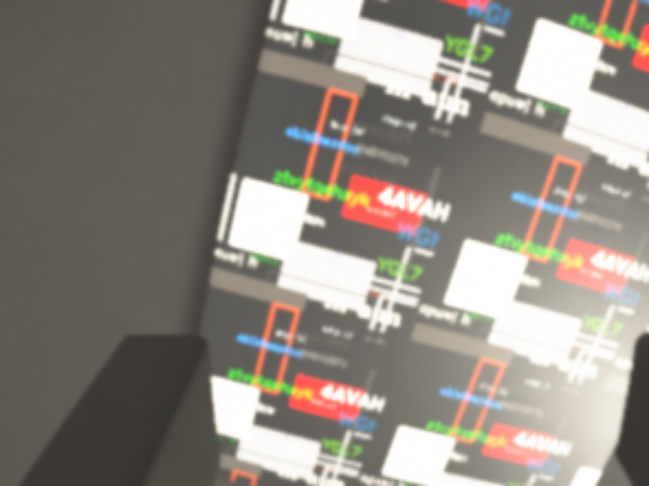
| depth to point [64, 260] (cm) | 23.4 |
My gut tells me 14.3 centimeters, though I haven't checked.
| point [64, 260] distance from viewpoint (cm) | 23.4 |
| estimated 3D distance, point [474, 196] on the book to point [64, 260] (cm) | 14 |
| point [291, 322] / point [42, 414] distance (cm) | 11.6 |
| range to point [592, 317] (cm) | 21.1 |
